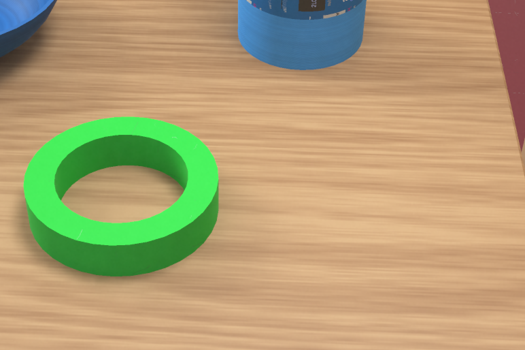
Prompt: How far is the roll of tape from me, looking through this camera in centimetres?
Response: 59 cm

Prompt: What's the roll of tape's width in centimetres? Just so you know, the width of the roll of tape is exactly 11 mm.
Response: I think there's been a mix-up: it looks like 10.7 cm, not 11 mm.

